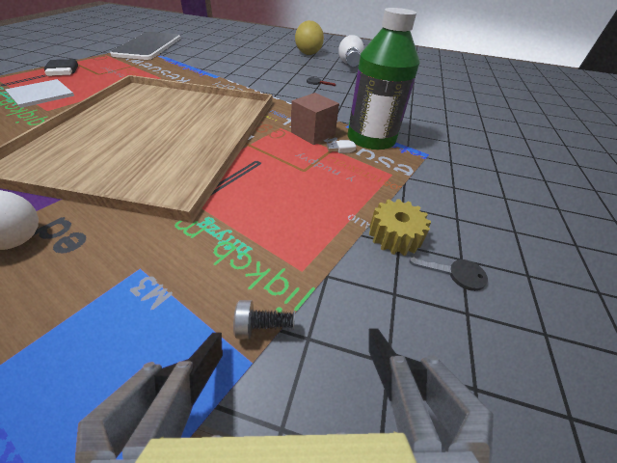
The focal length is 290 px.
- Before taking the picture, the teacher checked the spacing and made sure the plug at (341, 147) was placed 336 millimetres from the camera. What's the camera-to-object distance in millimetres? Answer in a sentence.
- The answer is 336 millimetres.
